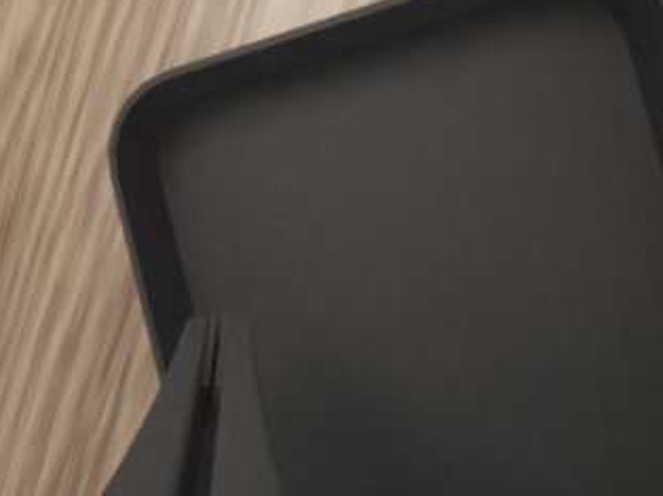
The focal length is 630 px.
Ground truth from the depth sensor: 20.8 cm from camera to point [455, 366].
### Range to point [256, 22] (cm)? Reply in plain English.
Depth: 20.6 cm.

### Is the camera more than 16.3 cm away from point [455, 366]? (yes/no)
Yes

